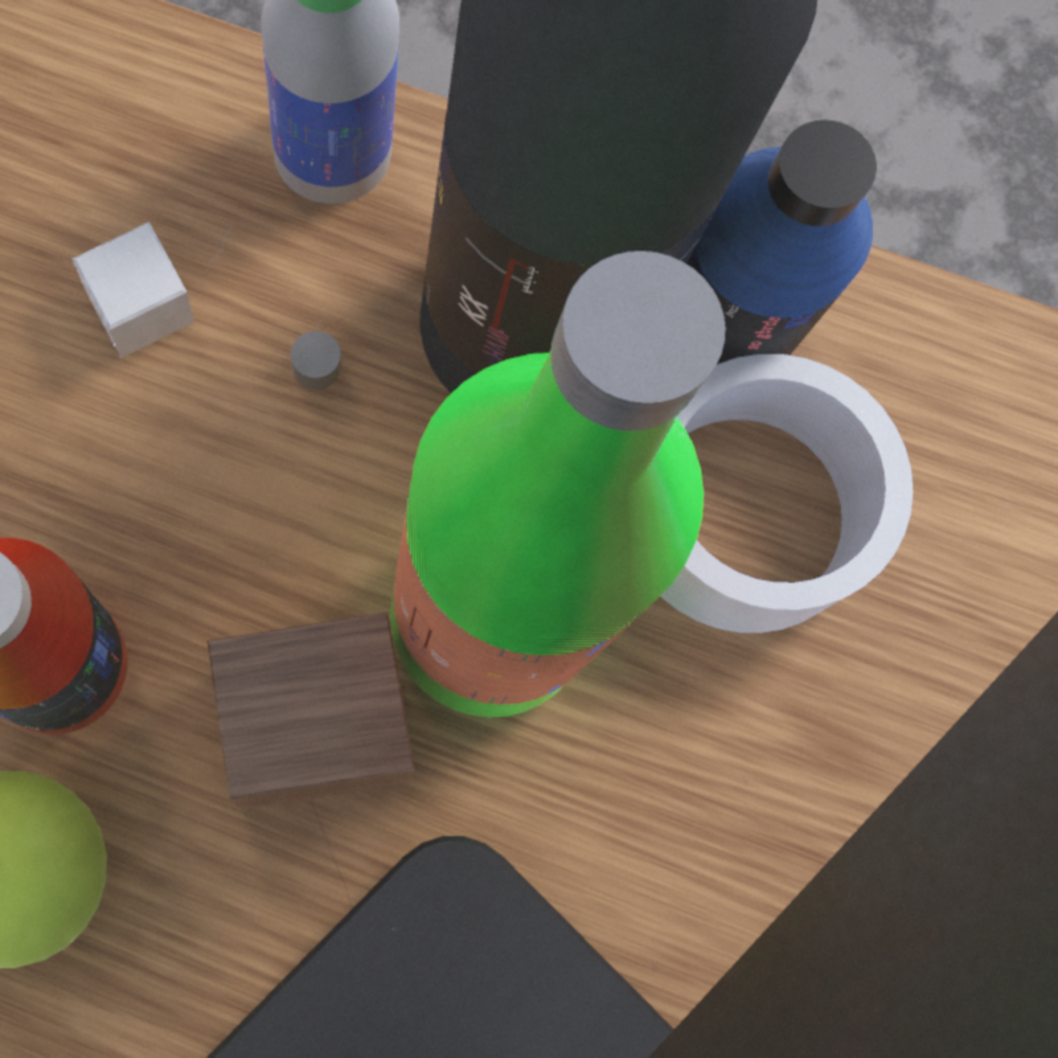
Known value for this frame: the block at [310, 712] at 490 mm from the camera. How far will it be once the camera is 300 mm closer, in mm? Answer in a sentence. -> It works out to 190 mm.
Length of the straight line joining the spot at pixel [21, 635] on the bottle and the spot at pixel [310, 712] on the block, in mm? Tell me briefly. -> 101 mm
